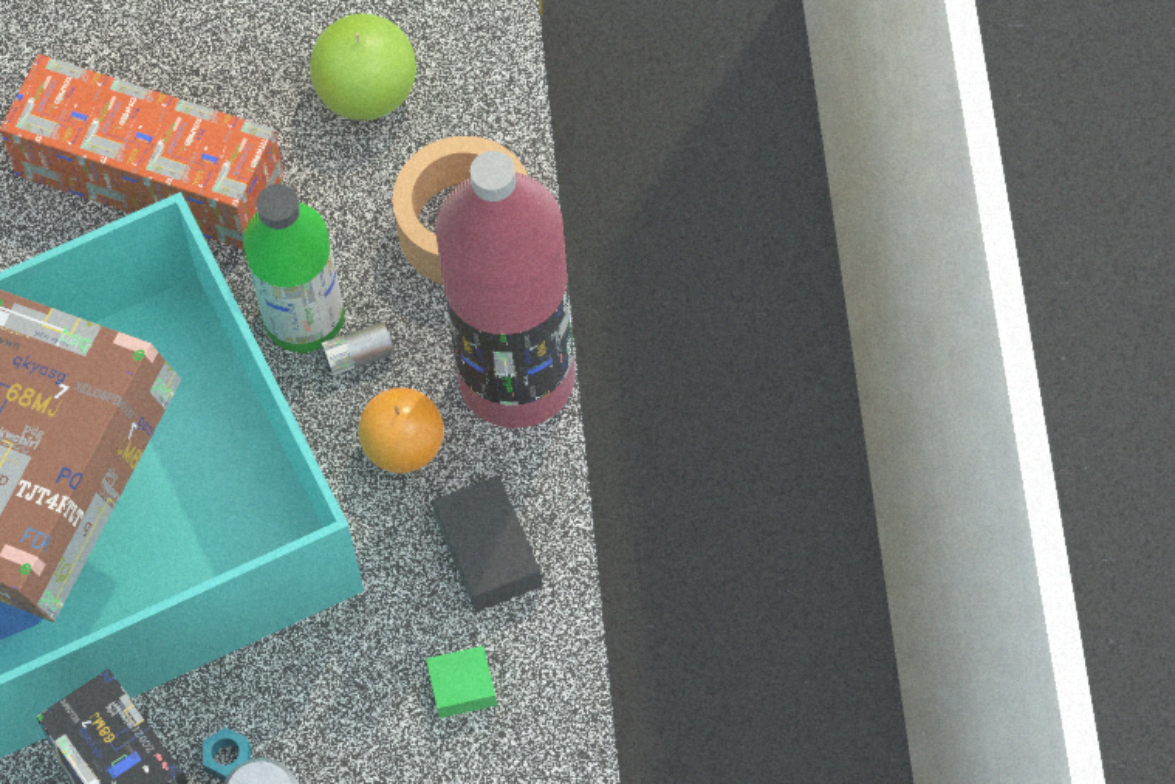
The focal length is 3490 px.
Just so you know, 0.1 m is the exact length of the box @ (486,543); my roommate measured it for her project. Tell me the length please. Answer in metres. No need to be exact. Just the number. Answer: 0.1
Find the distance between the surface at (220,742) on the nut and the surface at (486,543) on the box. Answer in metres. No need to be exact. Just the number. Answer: 0.3
